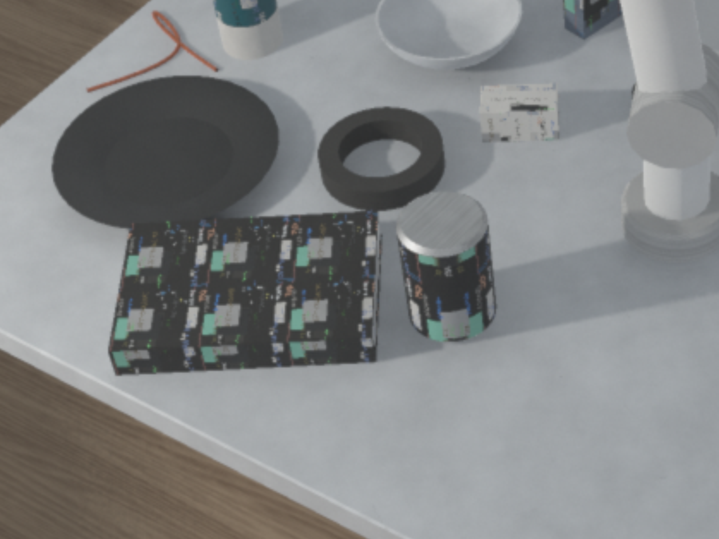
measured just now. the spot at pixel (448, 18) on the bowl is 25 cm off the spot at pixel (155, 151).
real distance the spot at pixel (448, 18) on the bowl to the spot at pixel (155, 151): 25 cm
